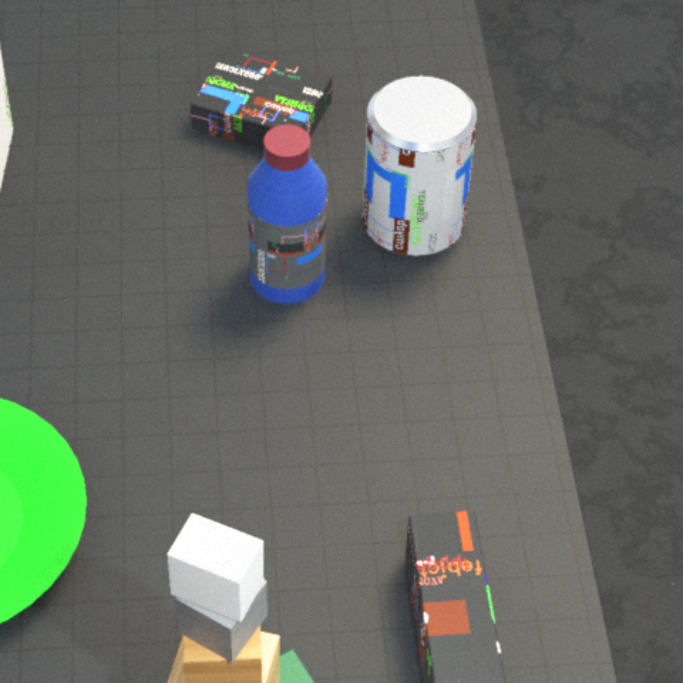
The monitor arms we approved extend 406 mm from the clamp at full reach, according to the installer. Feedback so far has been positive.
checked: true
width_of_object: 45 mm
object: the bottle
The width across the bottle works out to 45 mm.
